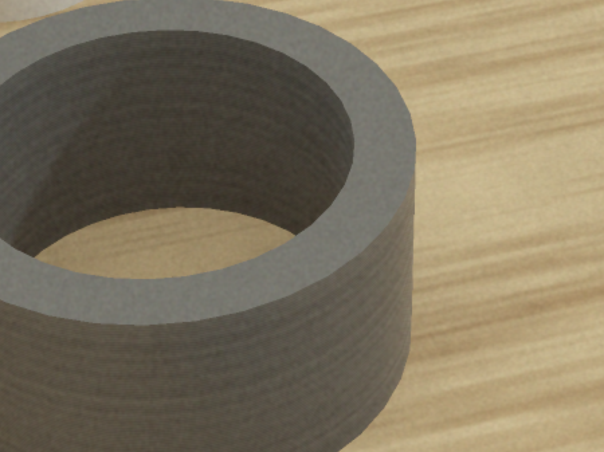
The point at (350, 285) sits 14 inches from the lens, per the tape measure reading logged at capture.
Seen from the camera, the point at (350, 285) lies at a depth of 14 inches.
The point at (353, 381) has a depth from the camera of 14.7 inches.
